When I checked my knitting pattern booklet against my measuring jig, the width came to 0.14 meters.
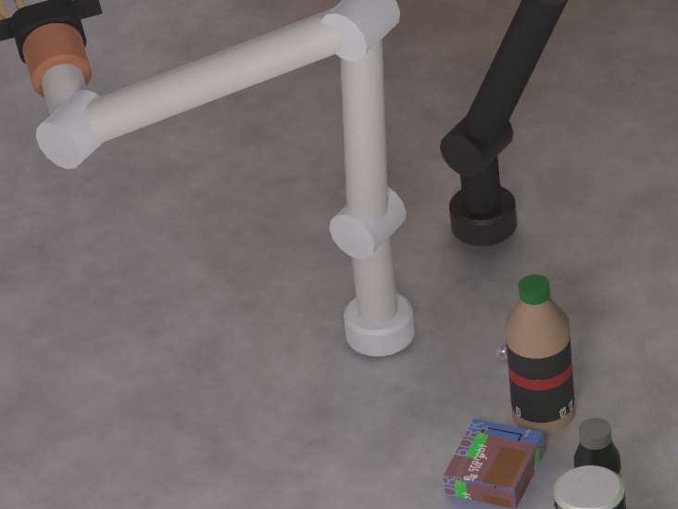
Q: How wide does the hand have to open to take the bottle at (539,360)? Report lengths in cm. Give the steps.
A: Depth ≈ 386.2 cm
Edge pixels: (508, 356), (570, 351)
Apparent span = sqrt((570 - 508)^2 + (356 - 351)^2) = 62 px
Focal length ≈ 4010 px
True span = depth * apparent span / focal length = 386.2 * 62 / 4010 = 6.0 cm
